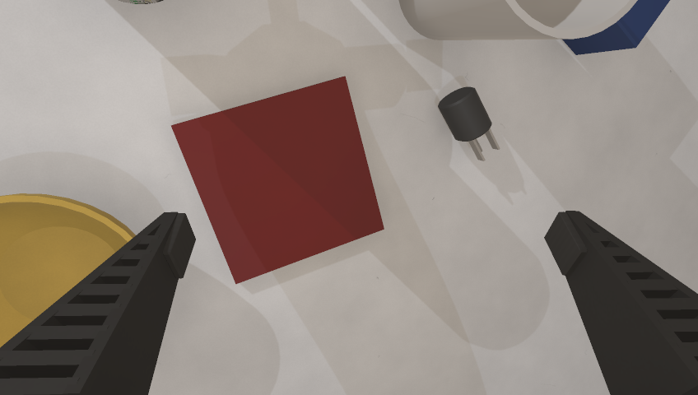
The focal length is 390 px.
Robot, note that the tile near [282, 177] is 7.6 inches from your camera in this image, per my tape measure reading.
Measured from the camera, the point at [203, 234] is 7.6 inches away.
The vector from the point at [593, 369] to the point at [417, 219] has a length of 8.1 inches.
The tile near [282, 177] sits 7.6 inches from the camera.
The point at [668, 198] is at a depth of 10.9 inches.
